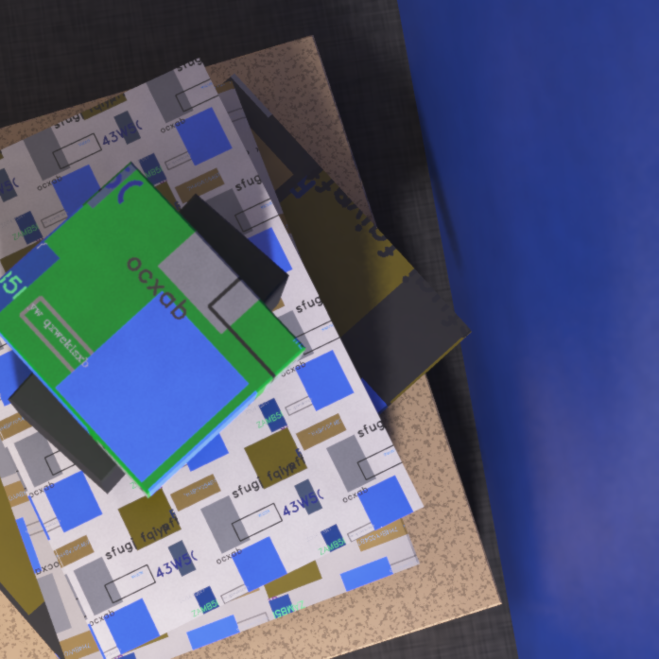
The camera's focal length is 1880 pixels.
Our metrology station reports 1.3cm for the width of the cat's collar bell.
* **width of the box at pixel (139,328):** 9cm
